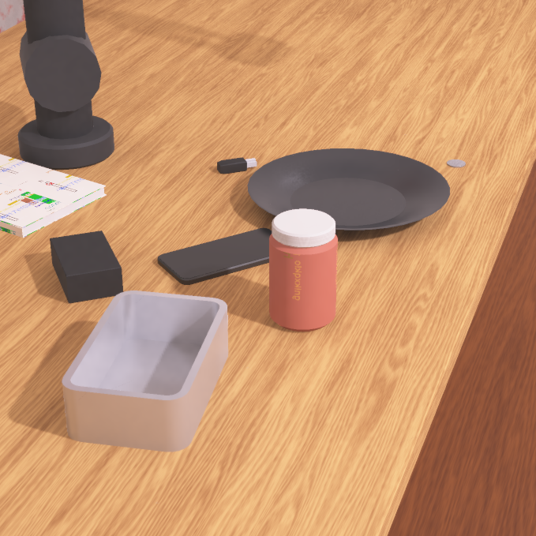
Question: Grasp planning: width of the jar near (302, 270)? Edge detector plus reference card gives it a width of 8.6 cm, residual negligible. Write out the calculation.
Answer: Actual size = 8.6 cm (as stated)
Answer: 8.6 cm
